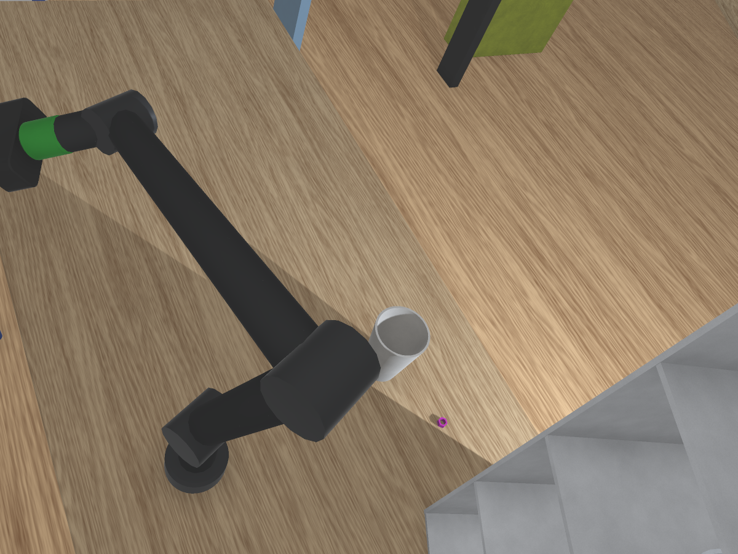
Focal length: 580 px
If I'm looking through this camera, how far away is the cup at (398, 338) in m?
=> Approximately 0.861 m.
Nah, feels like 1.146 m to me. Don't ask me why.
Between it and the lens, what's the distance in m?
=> Approximately 0.861 m.
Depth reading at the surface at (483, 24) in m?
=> Approximately 2.438 m.
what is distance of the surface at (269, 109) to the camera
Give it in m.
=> Approximately 1.119 m.
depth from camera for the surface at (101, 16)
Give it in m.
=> Approximately 1.126 m.
